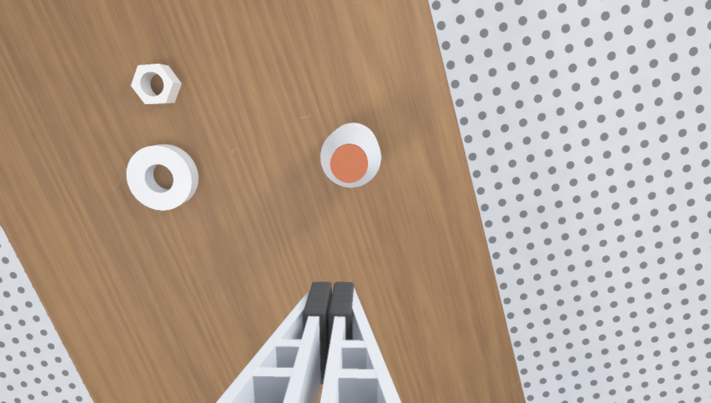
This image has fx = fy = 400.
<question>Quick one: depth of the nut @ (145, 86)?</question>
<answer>It's roughly 16.7 in from the lens.</answer>
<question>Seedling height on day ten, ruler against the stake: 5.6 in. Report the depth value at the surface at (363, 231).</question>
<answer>About 18.4 in from the camera.</answer>
